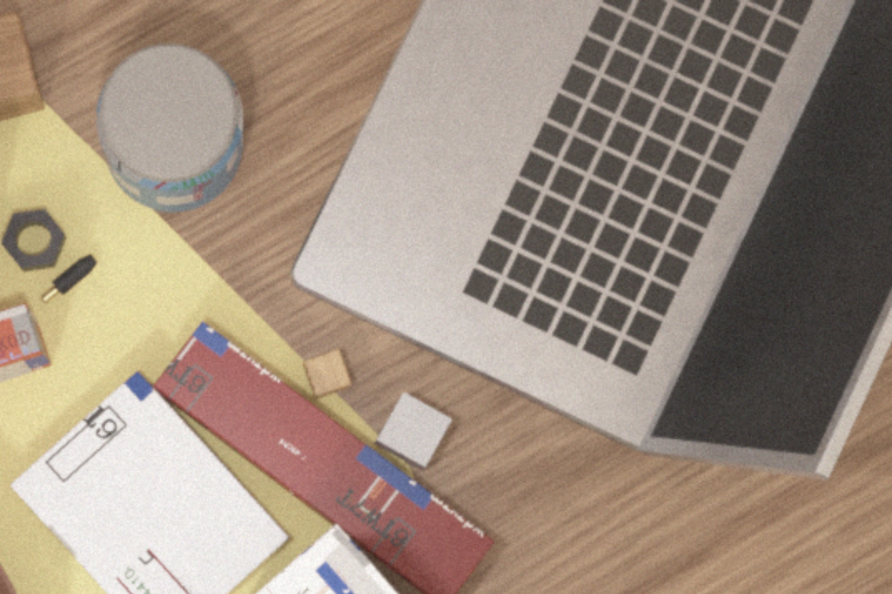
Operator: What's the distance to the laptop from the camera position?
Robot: Approximately 4.3 ft.
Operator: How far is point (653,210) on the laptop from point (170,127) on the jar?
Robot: Approximately 1 ft.
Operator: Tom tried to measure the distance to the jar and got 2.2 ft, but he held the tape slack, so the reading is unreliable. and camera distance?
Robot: Approximately 4.1 ft.
